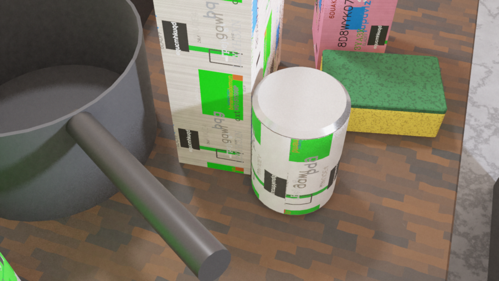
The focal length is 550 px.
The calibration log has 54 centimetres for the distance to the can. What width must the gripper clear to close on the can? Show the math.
Depth = 54.0 cm (from the question)
Endpoints: (252, 140), (343, 141)
Span in the image = √((343 - 252)² + (141 - 140)²) = 91 px
Actual span = depth · span in the image / focal length = 54.0 · 91 / 550 = 8.9 cm
